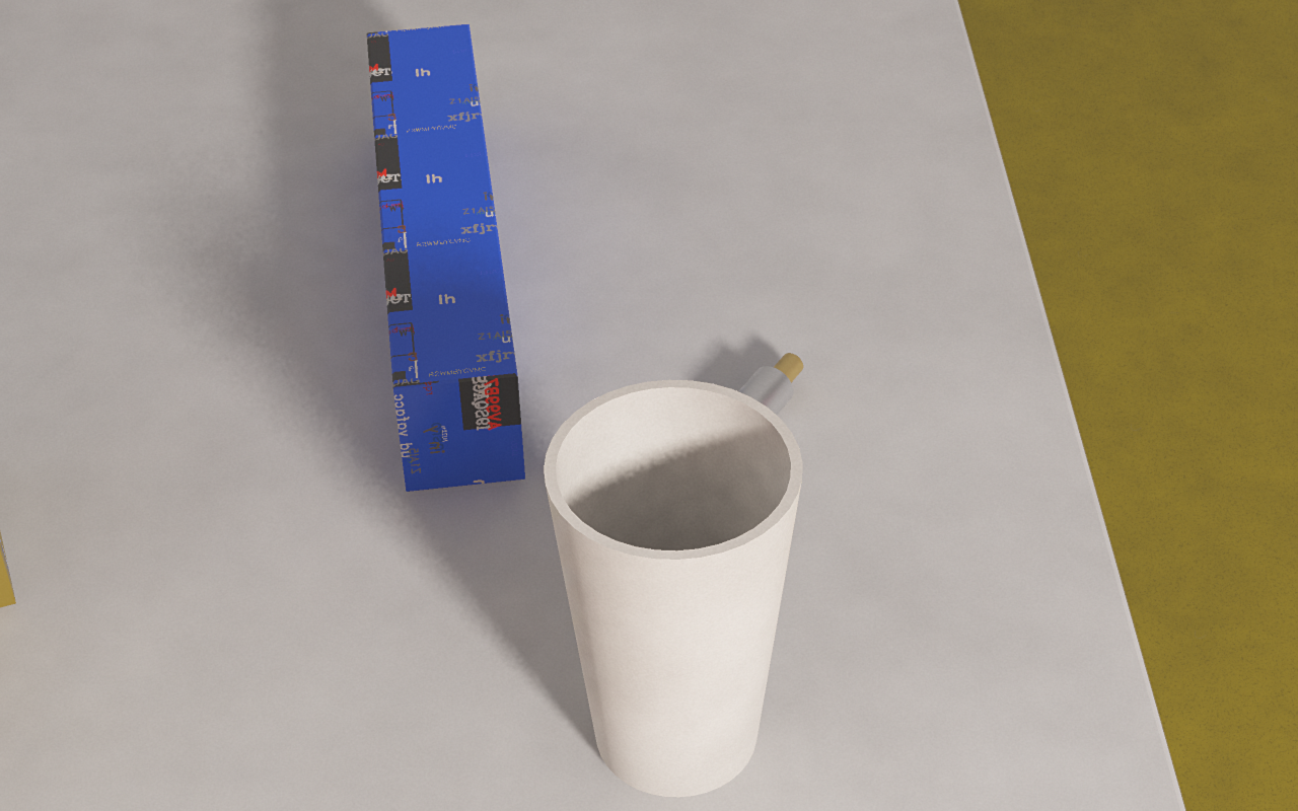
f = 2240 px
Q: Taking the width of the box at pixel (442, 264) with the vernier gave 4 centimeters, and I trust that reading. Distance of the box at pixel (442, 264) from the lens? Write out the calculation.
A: Actual span ≈ 4.0 cm (given)
Opposite edges: (383, 262), (500, 250)
Span in the image = sqrt((500 - 383)^2 + (262 - 250)^2) = 118 px
Distance from the camera = focal length * actual span / span in the image = 2240 * 4.0 / 118 = 75.9 cm
